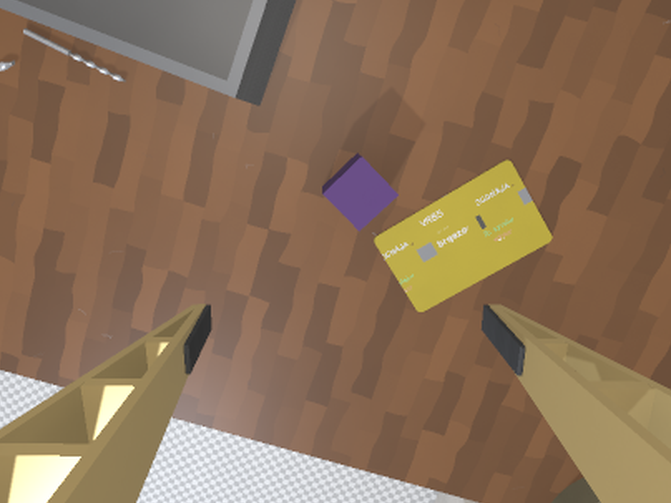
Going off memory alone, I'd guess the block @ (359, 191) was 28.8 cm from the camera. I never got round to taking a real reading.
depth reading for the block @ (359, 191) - 20.6 cm.
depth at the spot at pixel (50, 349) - 25.5 cm.
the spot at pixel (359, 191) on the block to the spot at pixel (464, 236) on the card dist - 7.3 cm.
